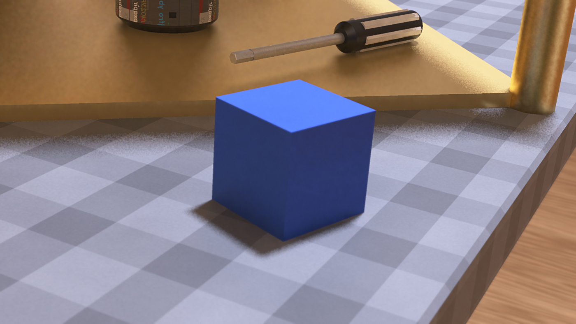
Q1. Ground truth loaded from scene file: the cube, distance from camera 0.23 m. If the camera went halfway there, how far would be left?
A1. It works out to 0.115 m.

